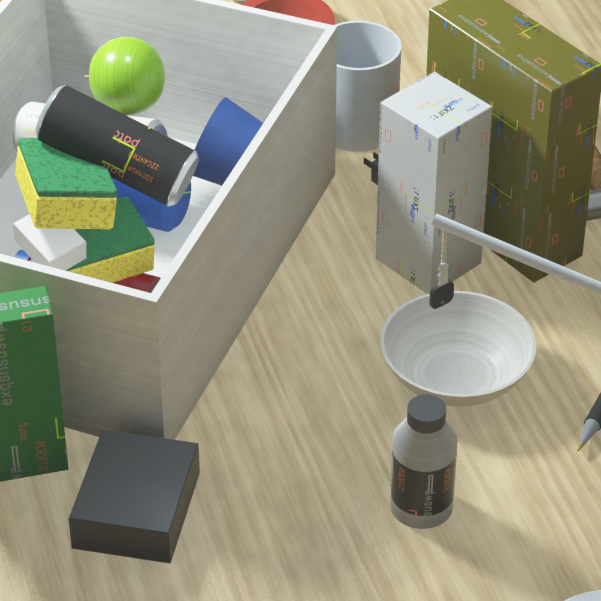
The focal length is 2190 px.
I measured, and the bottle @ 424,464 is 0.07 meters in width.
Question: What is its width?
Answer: 0.07 meters

